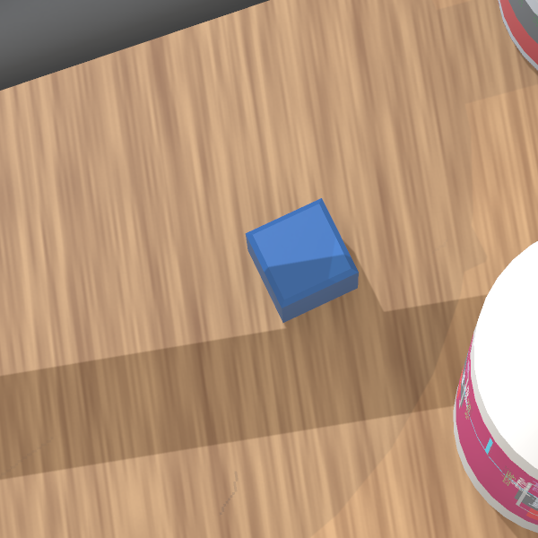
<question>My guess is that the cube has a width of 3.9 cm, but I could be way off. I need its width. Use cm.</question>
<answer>2.4 cm</answer>
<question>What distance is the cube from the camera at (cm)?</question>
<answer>63.3 cm</answer>
